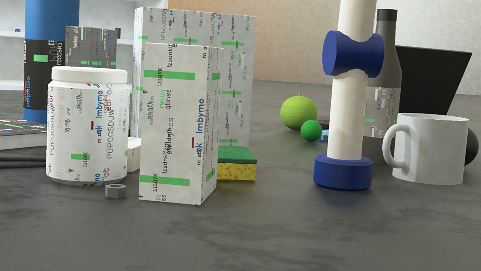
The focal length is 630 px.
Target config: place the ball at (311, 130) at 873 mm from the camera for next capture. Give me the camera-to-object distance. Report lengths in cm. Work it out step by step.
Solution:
Real size: about 3.9 cm
Opposite edges: (300, 130), (322, 130)
Size in the image = 322 - 300 = 22 px
Distance from the camera = focal length * real size / size in the image = 630 * 3.9 / 22 = 111.7 cm
